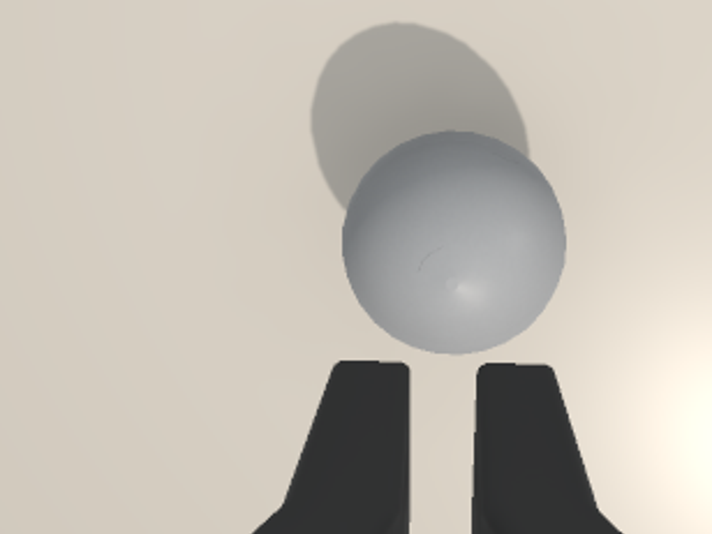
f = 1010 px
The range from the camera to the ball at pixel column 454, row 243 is 159 millimeters.
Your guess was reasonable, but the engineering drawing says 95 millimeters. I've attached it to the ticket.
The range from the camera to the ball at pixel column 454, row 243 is 95 millimeters.
